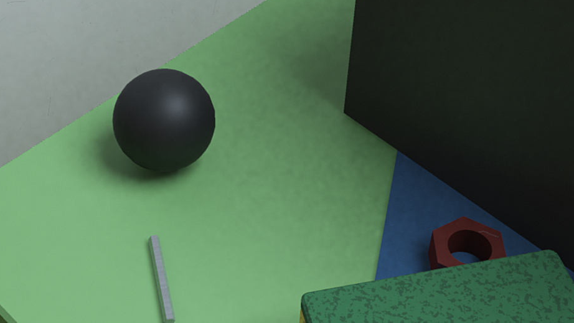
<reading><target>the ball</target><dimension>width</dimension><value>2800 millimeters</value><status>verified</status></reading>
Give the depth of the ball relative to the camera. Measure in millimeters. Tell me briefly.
Looks like 403 millimeters.
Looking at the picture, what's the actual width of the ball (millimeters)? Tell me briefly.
That 2800 millimeters doesn't fit this picture. I'd estimate 42 millimeters.
